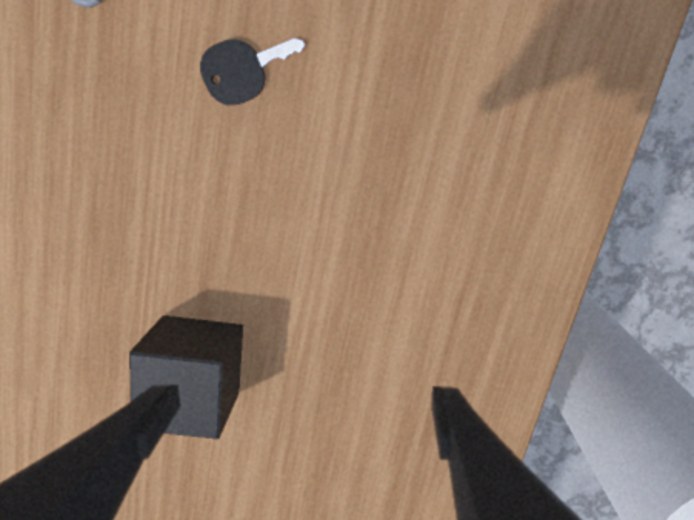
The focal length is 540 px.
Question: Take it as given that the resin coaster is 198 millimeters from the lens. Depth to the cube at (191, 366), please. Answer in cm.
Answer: Around 24.1 centimetres.

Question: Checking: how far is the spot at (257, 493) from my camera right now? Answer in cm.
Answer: Its depth is about 31.1 centimetres.

